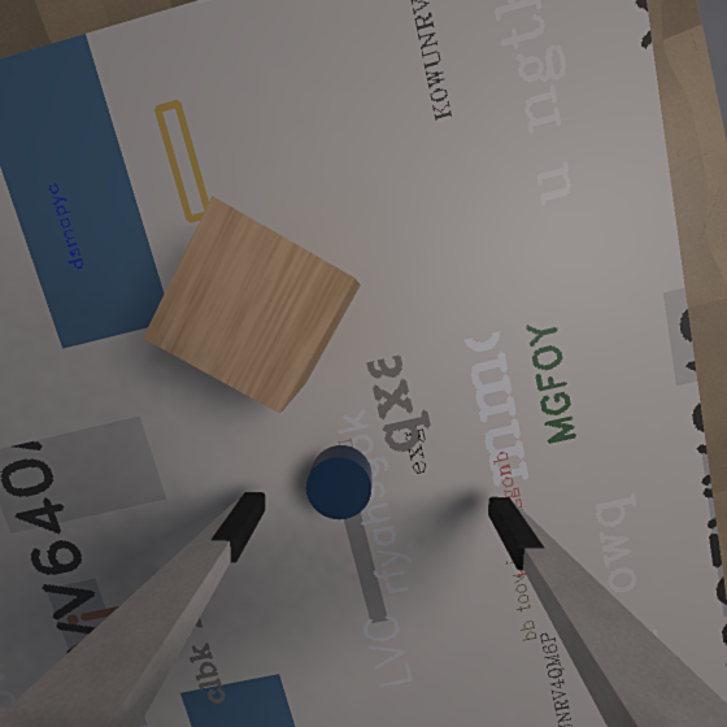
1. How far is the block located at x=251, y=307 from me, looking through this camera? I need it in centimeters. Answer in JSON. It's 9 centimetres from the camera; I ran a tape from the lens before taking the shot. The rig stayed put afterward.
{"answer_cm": 9}
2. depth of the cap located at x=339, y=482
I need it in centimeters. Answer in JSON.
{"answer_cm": 12}
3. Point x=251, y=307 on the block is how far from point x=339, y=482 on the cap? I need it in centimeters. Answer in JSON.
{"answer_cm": 5.8}
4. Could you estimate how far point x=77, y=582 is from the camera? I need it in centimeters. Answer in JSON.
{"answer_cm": 13.9}
